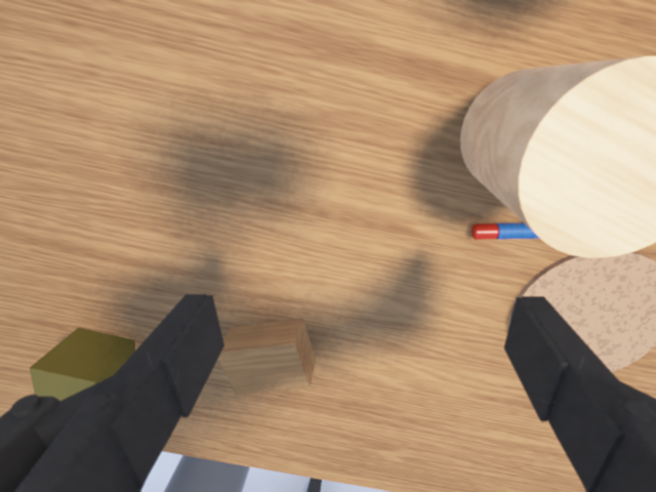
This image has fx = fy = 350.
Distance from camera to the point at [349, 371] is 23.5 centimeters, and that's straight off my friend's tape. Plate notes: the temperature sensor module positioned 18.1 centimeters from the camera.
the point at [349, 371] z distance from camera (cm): 23.5
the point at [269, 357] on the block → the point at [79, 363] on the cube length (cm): 11.5
